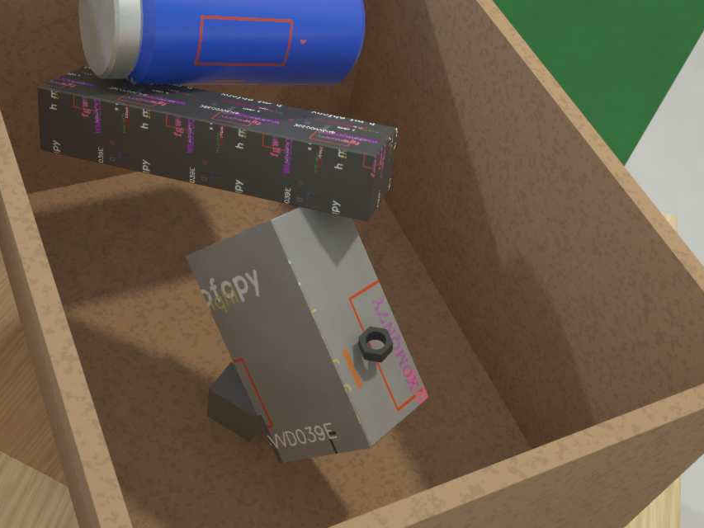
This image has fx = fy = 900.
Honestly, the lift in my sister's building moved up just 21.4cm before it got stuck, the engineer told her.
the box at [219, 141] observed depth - 47cm
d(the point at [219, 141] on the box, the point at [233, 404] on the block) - 17.2cm
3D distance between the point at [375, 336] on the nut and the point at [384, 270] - 20.6cm
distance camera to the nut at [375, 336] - 47.8cm
